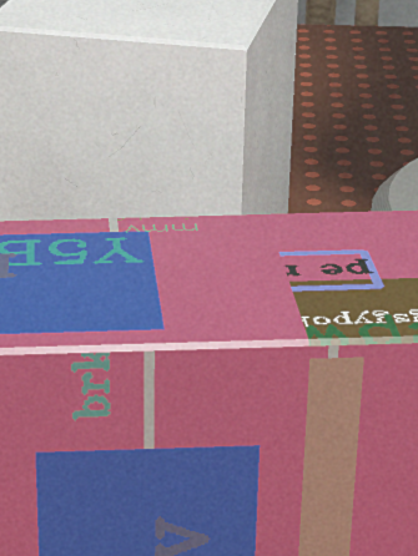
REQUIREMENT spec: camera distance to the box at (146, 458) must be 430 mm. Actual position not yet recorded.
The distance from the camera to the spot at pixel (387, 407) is 240 mm.
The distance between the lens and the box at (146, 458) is 239 mm.
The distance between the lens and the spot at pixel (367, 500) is 248 mm.
